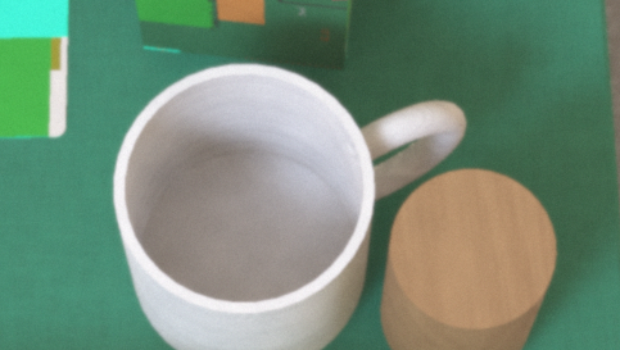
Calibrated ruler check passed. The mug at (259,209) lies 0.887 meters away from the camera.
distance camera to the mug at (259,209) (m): 0.887
